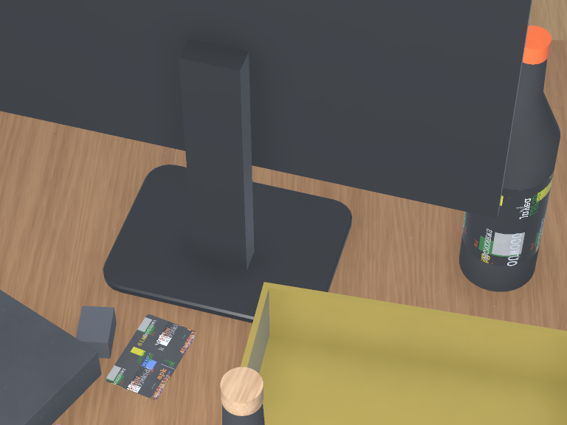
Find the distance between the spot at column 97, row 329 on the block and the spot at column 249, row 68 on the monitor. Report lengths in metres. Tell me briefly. Estimated: 0.3 meters.
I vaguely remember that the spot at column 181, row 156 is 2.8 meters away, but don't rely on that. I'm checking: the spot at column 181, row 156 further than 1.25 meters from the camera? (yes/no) yes
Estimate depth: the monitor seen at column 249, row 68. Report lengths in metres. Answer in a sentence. The monitor seen at column 249, row 68 sits about 1.36 meters away.
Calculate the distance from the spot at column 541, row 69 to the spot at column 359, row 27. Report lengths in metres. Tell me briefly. Close to 0.17 meters.
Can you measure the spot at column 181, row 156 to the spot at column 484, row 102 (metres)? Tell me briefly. About 0.44 meters.
